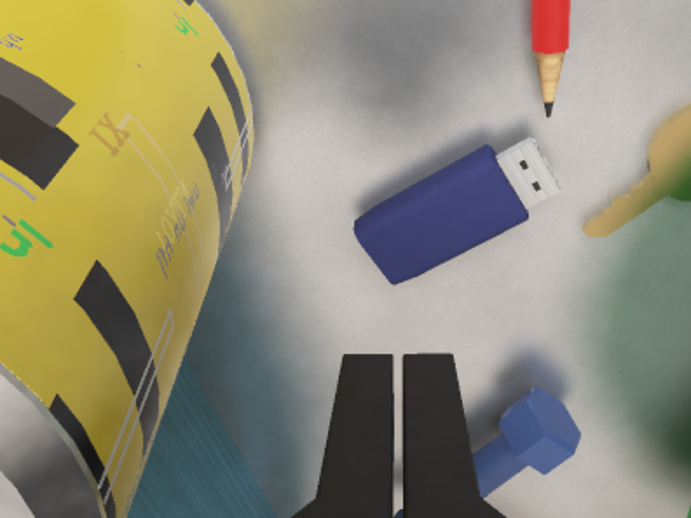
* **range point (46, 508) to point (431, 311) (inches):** 5
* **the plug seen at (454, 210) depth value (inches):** 7
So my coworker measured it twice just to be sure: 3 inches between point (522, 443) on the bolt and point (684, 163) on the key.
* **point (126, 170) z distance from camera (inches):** 4
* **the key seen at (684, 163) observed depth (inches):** 6
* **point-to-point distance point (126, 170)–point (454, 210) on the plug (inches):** 3
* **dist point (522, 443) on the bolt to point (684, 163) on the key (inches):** 3
